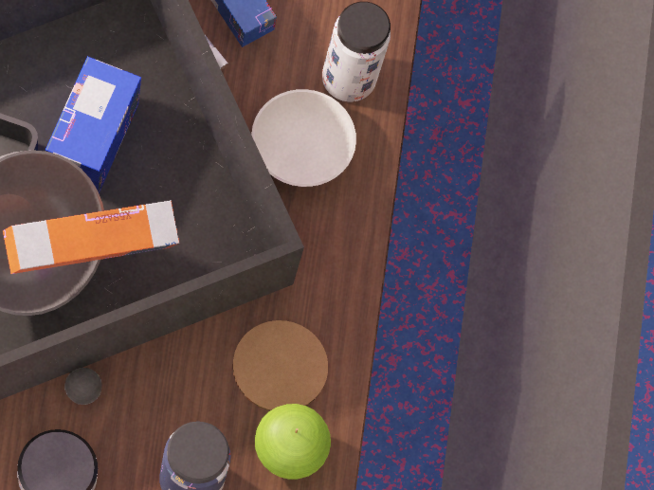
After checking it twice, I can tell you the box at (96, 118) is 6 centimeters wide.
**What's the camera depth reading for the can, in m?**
2.41

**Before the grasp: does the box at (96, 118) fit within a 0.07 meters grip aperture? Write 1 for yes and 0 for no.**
1

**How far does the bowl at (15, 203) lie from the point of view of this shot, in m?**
2.45

